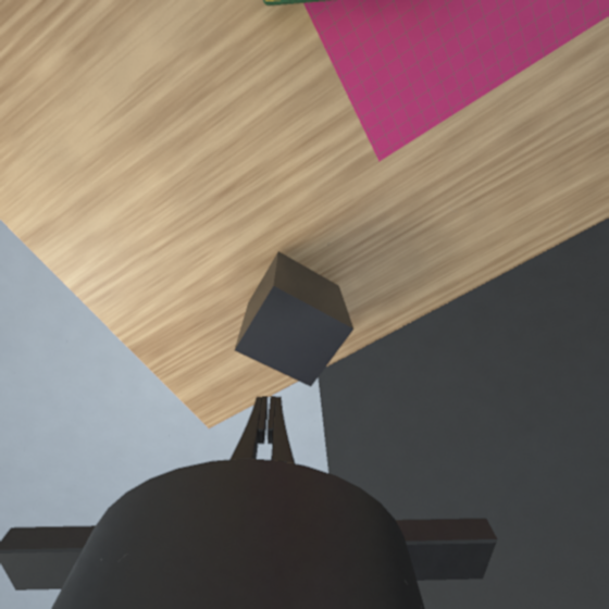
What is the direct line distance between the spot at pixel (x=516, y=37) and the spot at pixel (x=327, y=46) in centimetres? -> 11.3
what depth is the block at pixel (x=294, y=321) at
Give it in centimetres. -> 19.8
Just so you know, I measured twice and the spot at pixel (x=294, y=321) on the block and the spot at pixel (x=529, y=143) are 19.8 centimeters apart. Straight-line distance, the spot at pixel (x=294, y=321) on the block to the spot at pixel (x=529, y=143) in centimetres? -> 19.8
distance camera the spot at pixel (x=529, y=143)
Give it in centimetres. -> 22.8
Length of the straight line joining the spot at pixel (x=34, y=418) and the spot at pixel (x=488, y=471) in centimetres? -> 157.2
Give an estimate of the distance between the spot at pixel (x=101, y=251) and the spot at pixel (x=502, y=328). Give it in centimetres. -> 60.8
